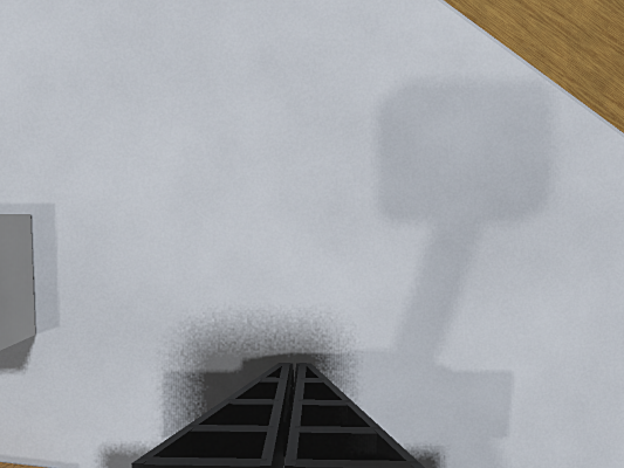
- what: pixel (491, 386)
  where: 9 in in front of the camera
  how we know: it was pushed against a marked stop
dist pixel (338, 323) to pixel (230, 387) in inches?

about 2.1 in

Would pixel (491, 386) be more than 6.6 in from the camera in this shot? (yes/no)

yes

